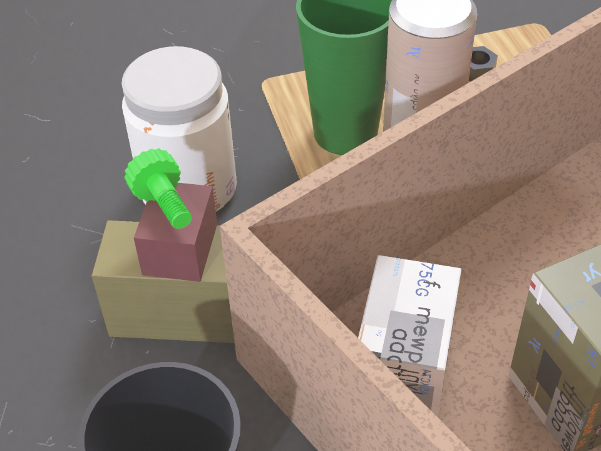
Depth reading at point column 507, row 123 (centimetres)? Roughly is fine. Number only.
61

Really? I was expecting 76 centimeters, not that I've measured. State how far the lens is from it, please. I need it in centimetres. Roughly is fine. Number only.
61

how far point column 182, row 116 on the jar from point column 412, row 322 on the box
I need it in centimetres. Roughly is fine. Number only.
19

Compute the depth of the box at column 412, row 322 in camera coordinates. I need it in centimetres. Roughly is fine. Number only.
53

